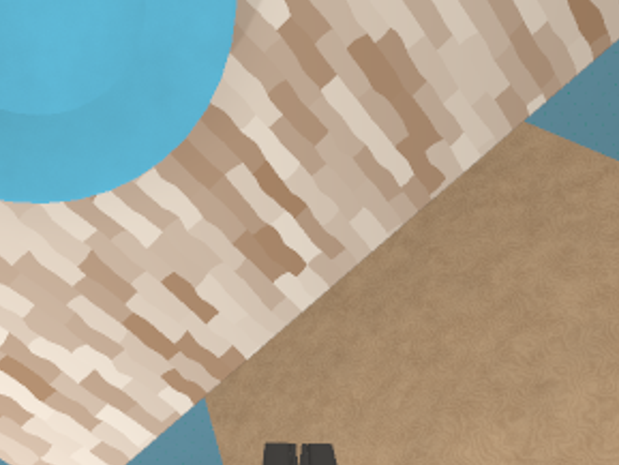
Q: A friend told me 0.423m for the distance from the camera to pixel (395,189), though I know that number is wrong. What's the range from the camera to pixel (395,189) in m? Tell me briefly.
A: The range from the camera to pixel (395,189) is 0.458m.
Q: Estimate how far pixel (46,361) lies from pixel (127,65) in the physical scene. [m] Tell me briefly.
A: As the crow flies, pixel (127,65) to pixel (46,361) is 0.202m.
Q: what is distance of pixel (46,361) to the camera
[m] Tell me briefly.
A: Seen from the camera, pixel (46,361) lies at a depth of 0.426m.
